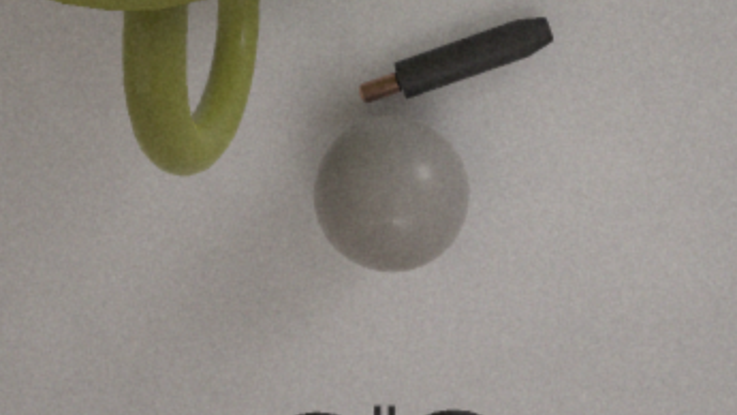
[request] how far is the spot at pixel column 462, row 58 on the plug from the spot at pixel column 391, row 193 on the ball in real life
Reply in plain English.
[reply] Roughly 4.3 centimeters in a straight line.
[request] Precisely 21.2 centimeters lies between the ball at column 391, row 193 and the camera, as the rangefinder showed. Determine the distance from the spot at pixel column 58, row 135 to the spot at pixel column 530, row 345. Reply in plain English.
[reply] 16.1 centimeters
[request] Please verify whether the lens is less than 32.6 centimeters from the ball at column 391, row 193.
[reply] yes
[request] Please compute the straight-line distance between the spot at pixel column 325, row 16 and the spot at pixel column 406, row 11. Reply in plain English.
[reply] I get 2.3 centimeters.
